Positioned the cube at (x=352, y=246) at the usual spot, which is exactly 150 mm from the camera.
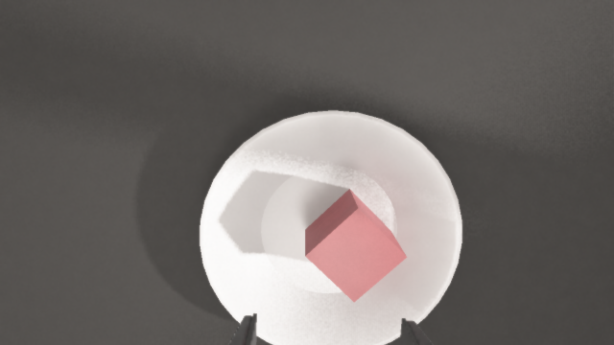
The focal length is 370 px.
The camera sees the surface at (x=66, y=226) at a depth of 182 mm.
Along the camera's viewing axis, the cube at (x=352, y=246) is 150 mm out.
